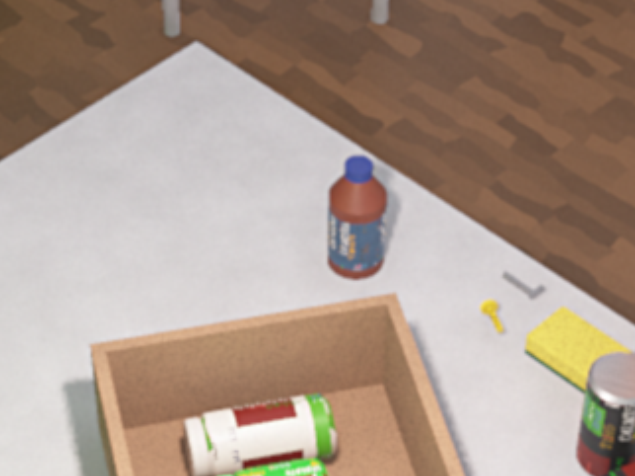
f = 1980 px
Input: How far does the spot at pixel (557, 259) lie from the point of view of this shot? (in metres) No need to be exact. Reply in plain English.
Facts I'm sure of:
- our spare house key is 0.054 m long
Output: 3.2 m from the camera.
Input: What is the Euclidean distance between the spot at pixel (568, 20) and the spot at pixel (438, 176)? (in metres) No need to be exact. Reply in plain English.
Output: Roughly 0.5 m.
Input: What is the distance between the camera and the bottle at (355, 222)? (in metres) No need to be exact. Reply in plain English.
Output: Maybe 2 m.
